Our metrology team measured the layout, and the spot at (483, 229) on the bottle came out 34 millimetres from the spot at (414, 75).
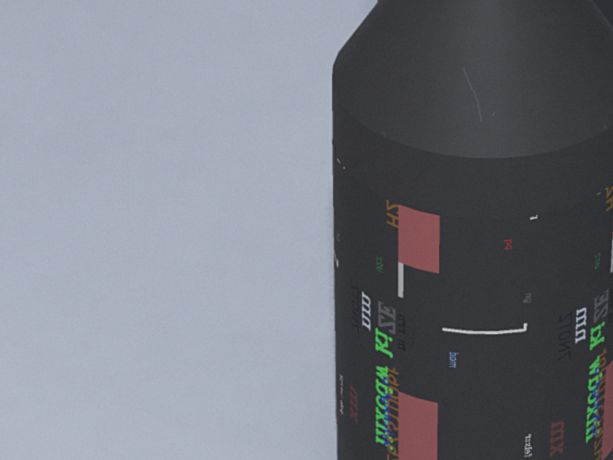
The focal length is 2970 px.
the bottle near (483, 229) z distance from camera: 595 millimetres.
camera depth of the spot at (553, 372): 619 millimetres.
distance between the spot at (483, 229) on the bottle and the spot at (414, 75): 34 millimetres.
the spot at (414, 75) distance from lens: 590 millimetres.
